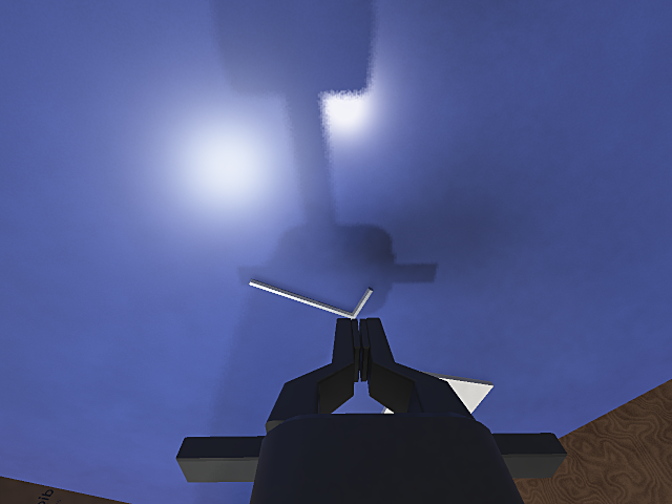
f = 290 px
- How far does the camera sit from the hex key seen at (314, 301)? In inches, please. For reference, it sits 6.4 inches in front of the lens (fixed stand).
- 6.4 inches, going by the figure you gave.
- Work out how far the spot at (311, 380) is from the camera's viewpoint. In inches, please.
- 3.4 inches from the camera.
